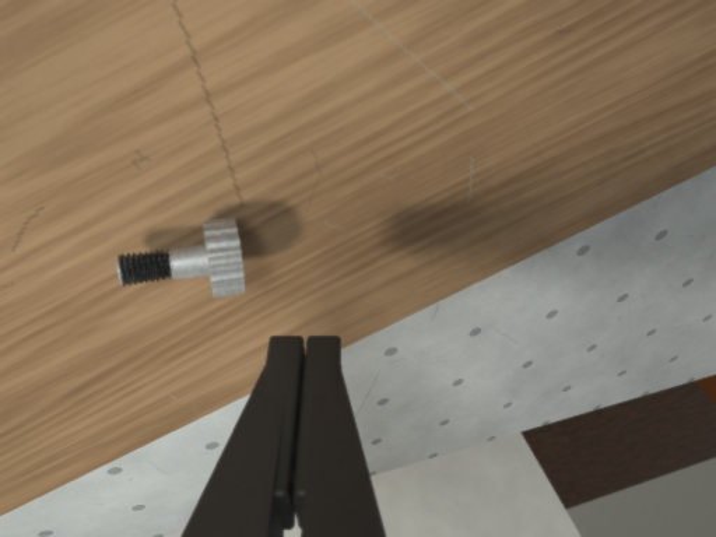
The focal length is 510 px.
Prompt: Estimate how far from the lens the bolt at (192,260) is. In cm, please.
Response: 12.1

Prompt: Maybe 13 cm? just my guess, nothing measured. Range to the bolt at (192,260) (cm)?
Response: 12.1

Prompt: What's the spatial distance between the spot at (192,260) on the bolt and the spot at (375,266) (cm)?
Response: 6

